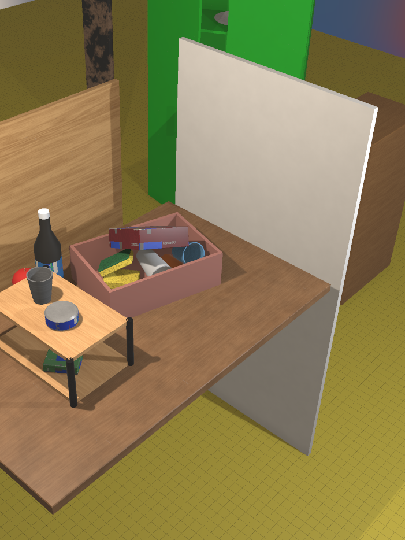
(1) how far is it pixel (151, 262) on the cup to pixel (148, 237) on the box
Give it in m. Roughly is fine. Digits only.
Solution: 0.1
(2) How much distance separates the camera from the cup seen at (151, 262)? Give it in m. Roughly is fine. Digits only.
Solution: 2.2
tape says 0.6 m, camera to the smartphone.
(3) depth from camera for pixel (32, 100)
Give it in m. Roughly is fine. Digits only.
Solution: 5.3
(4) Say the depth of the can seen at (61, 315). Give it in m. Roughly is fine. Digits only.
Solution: 1.9
